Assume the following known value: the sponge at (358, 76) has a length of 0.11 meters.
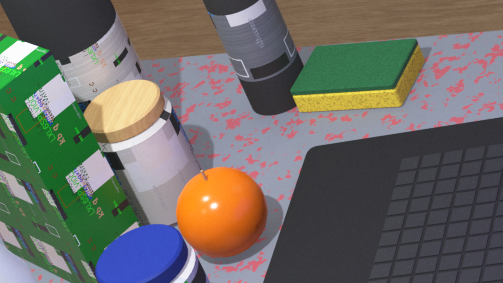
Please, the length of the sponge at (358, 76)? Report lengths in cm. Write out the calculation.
Real size ≈ 11.0 cm, as given
So the length is 11.0 cm.
